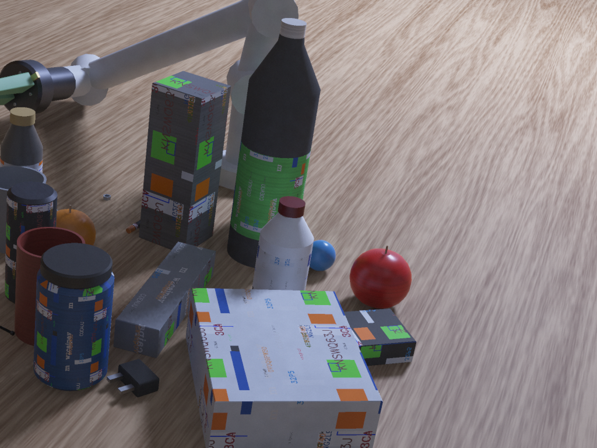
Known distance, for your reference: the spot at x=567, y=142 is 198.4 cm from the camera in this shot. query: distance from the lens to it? 198.4 cm
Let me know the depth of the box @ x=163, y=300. around 117.7 cm
